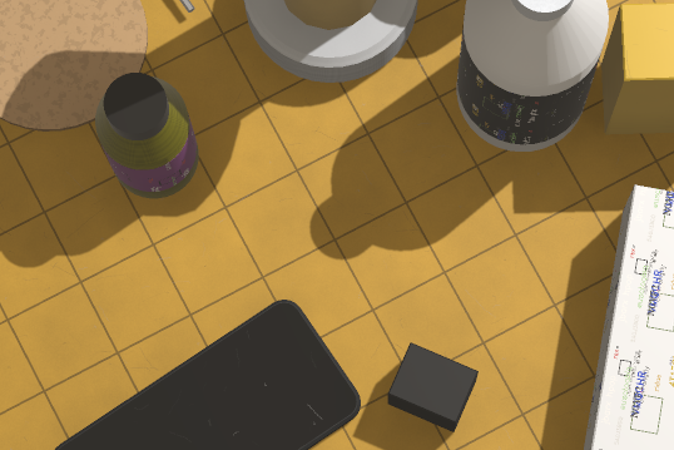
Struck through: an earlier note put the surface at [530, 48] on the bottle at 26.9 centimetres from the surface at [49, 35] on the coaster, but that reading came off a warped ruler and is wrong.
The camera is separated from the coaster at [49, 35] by 122.6 centimetres.
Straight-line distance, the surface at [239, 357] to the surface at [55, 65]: 18.2 centimetres.
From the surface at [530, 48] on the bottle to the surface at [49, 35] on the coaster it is 28 centimetres.
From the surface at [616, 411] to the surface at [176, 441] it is 22.1 centimetres.
